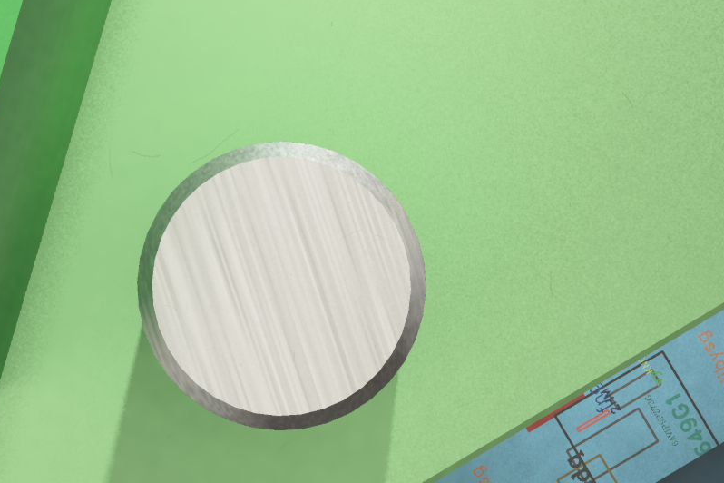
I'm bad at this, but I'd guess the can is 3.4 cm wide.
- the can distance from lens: 71.8 cm
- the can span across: 7.4 cm
